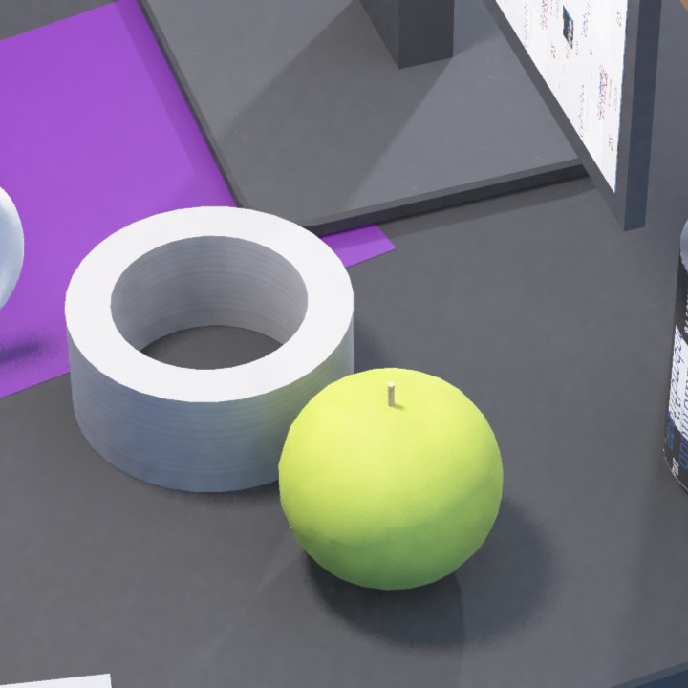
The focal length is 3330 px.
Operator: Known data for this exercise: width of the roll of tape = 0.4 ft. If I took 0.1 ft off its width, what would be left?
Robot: 0.3 ft
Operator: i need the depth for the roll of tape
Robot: 4.9 ft
